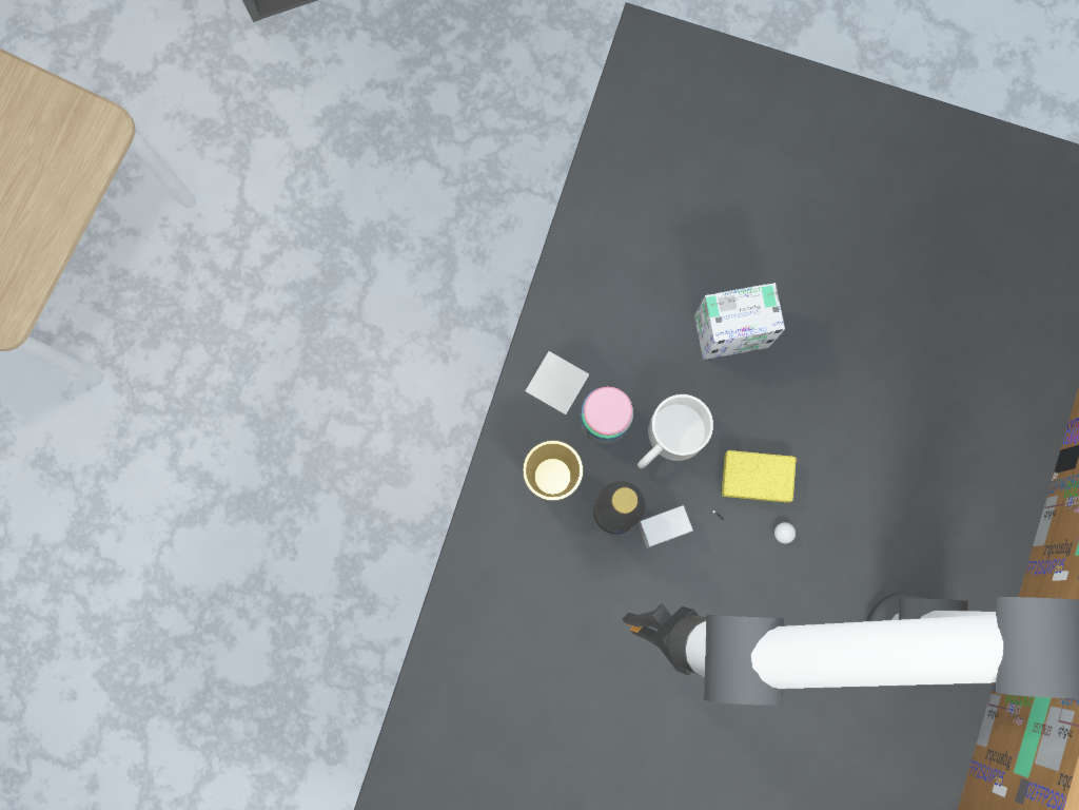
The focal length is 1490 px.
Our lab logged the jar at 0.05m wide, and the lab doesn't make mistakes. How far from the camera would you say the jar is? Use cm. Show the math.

Real size = 5.0 cm (given)
Opposite edges: (581, 415), (632, 415)
Apparent size = 632 − 581 = 51 px
Distance = focal length × real size ÷ apparent size = 1490 × 5.0 ÷ 51 = 146.1 cm
